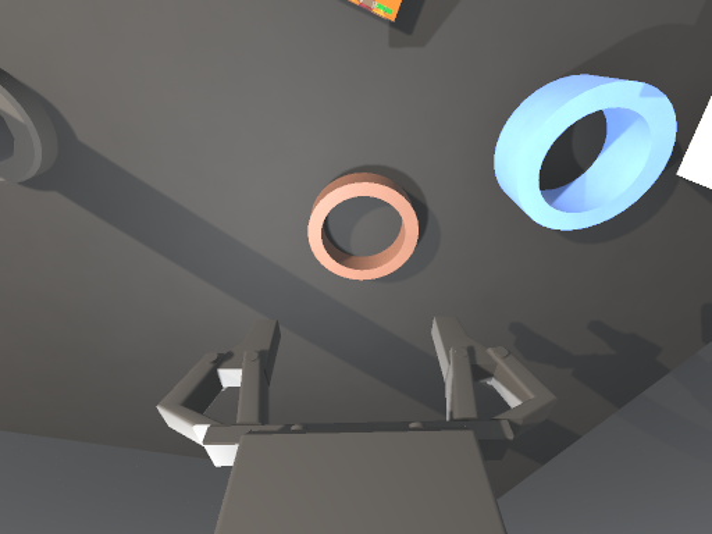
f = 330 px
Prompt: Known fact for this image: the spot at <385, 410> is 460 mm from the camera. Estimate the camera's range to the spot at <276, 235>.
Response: About 299 mm.

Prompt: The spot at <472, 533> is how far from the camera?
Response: About 66 mm.

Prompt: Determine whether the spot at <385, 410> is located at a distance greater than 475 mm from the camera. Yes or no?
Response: No.

